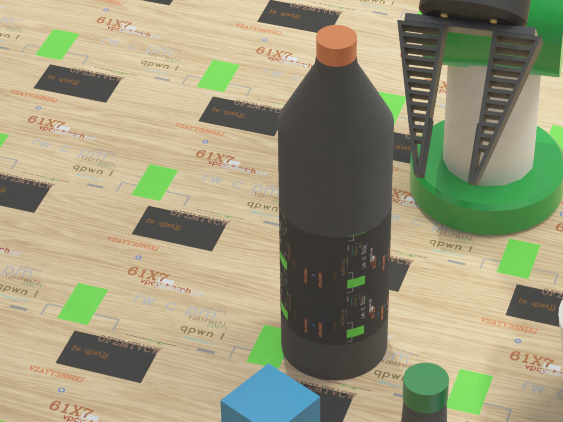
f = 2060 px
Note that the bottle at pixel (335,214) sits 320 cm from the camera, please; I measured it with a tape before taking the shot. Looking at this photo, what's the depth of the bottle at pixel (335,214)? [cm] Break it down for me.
Depth ≈ 320.0 cm (your figure)
There's nothing to calculate: the depth is 320.0 cm.
